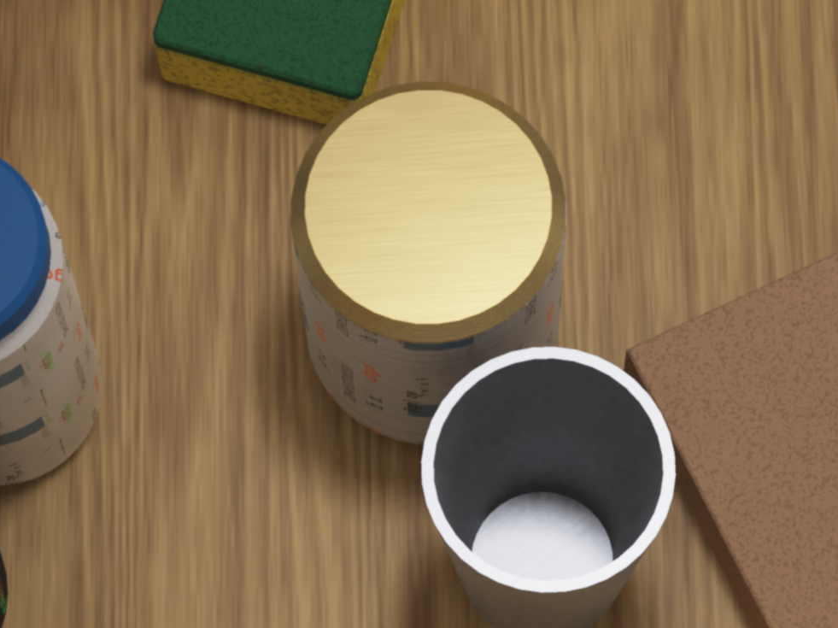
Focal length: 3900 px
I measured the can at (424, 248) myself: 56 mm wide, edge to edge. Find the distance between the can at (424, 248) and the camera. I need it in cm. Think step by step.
Real size = 5.6 cm (from the question)
Edge pixels: (299, 280), (564, 243)
Size in the image = sqrt((564 - 299)^2 + (280 - 243)^2) = 268 px
Distance = focal length * real size / size in the image = 3900 * 5.6 / 268 = 81.5 cm
